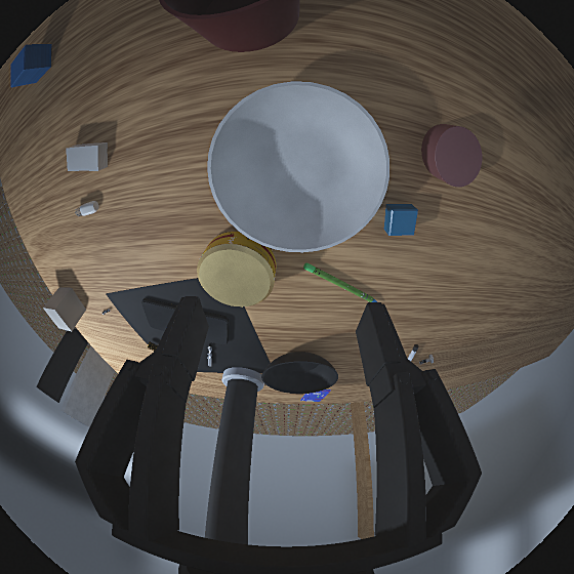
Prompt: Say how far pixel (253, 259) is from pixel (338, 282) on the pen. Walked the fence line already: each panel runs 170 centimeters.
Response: Straight line: 10.8 centimeters.

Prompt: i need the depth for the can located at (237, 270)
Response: 22 centimeters, roughly.

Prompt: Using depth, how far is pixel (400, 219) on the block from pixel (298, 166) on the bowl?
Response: Close to 10.9 centimeters.

